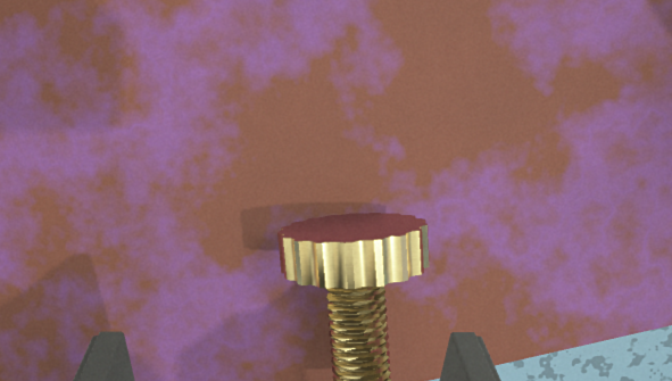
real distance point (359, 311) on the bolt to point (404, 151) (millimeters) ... 49
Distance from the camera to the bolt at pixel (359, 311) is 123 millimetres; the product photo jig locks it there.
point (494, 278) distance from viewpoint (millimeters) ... 150
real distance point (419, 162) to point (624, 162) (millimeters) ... 57
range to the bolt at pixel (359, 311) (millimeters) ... 123
